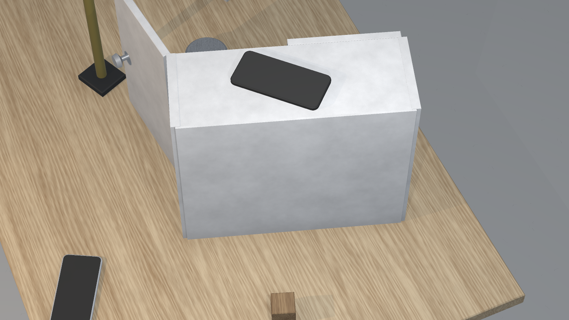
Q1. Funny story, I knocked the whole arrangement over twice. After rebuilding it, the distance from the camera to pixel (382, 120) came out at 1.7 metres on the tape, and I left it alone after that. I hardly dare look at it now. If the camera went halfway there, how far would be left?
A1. 0.85 metres

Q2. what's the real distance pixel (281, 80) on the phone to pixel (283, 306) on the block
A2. Approx. 0.32 metres

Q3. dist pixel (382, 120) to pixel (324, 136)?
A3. Approx. 0.08 metres

